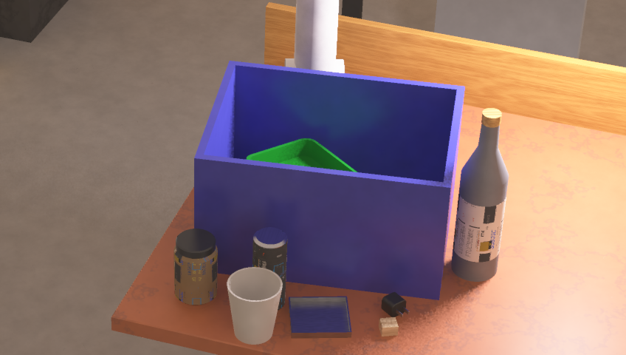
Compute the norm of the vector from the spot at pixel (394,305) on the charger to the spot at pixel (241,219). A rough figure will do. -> 0.3m
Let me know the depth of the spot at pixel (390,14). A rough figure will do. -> 5.1m
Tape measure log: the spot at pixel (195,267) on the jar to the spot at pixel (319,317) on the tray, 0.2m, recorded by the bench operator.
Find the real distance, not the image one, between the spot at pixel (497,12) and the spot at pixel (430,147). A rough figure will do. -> 1.5m
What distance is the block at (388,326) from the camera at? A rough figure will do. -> 2.6m
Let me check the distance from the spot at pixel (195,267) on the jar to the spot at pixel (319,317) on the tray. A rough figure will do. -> 0.2m
